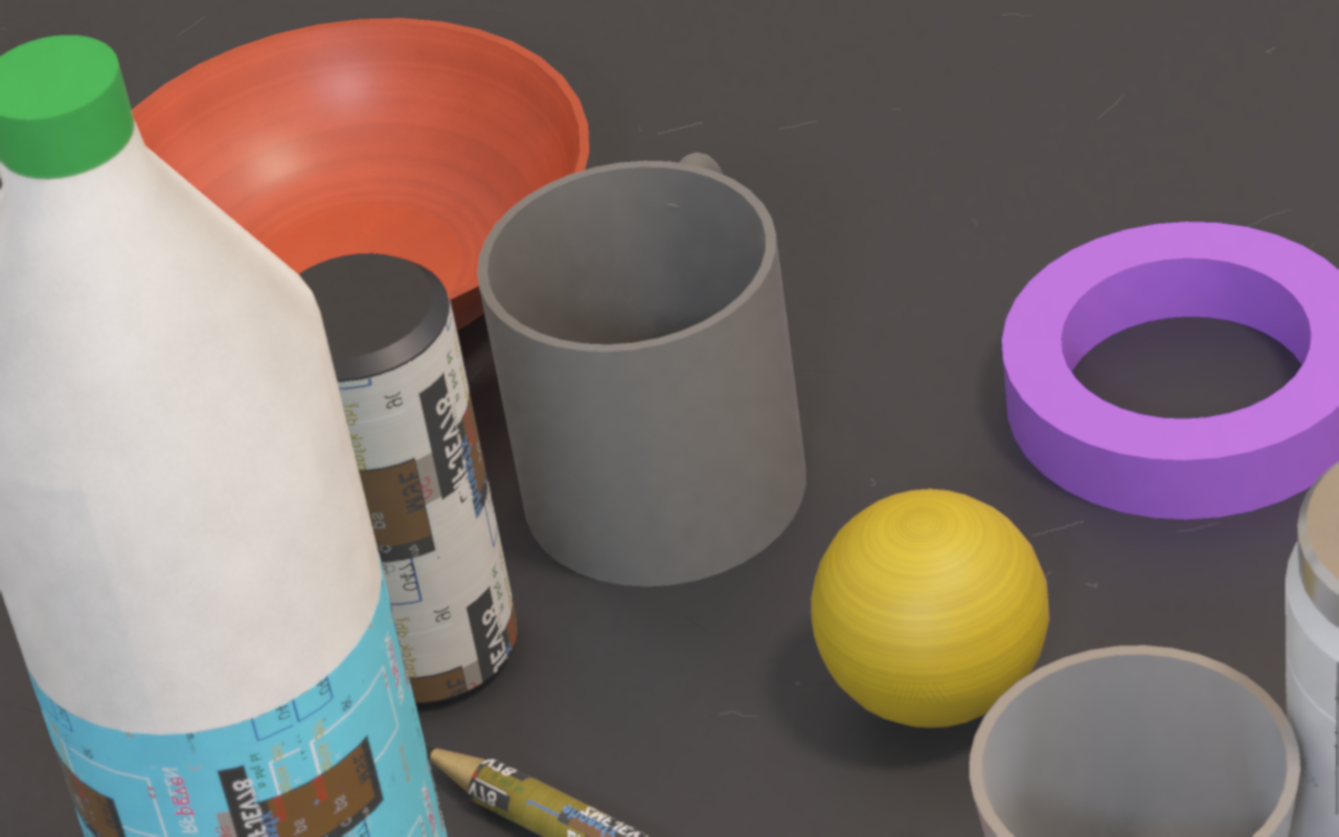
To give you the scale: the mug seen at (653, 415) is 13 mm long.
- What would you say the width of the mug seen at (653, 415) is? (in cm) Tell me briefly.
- 8.6cm wide.
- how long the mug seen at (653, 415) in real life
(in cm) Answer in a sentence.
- It looks closer to 12.8cm, so I'd double-check that 13 mm.
